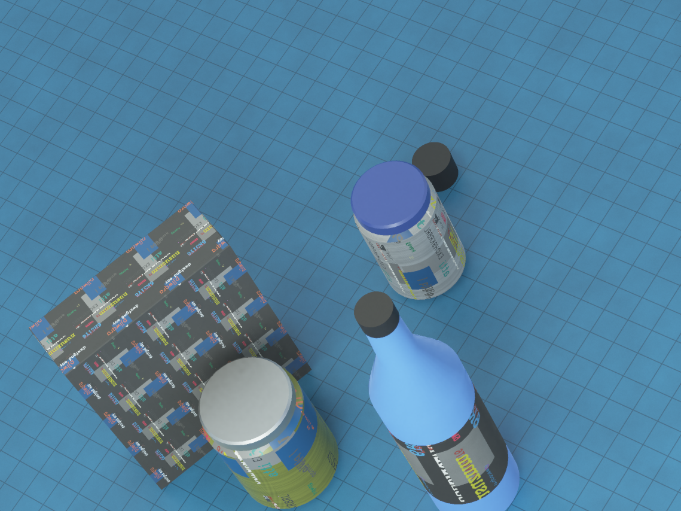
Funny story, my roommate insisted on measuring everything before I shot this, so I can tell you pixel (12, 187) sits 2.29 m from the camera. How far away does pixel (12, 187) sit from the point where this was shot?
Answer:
2.29 m
